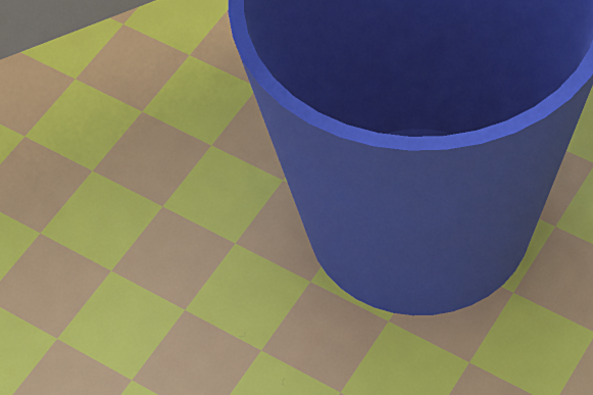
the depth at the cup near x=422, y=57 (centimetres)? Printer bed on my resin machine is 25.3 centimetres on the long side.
35.4 centimetres

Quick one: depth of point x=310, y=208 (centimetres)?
32.2 centimetres

